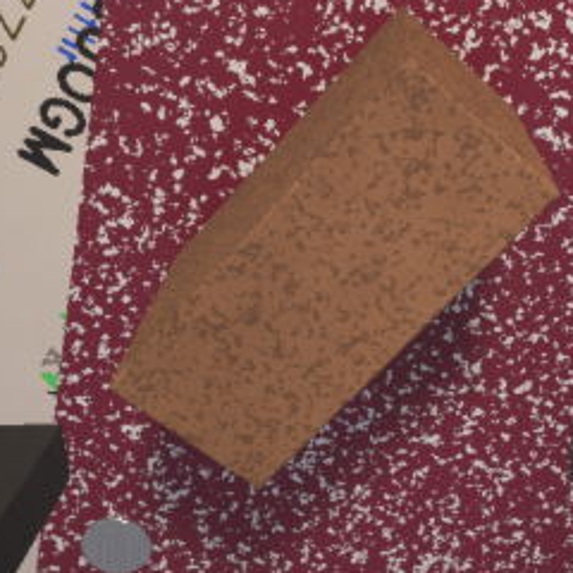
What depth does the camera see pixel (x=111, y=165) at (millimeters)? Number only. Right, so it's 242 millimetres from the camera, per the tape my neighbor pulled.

242

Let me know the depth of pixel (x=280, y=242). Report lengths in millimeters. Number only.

174

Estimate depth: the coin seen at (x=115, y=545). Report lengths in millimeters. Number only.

298

